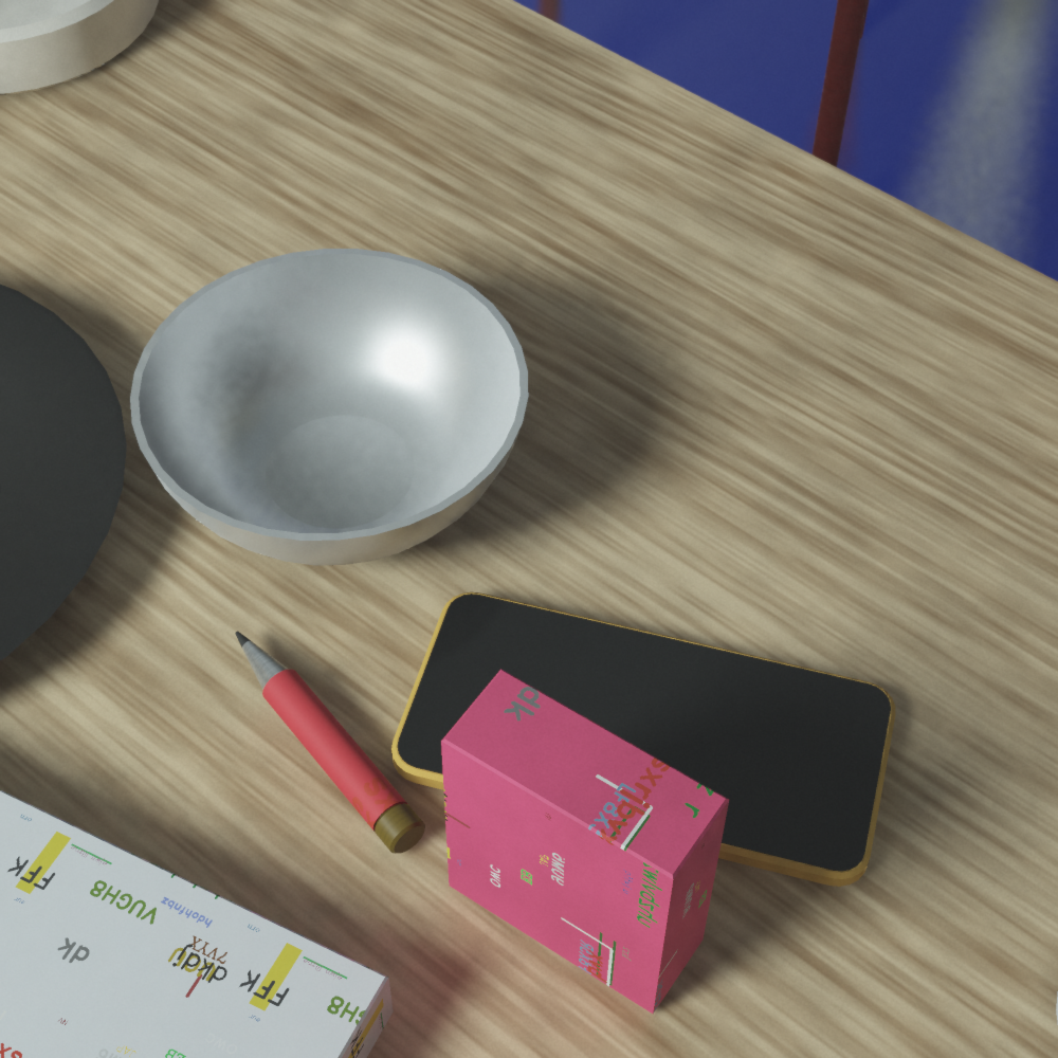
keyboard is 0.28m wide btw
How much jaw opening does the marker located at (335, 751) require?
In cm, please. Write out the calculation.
Distance ≈ 60.5 cm
Edge pixels: (309, 752), (341, 725)
Apparent size = √((341 - 309)² + (752 - 725)²) = 42 px
Focal length ≈ 1820 px
Physical size = distance · apparent size / focal length = 60.5 · 42 / 1820 = 1.4 cm
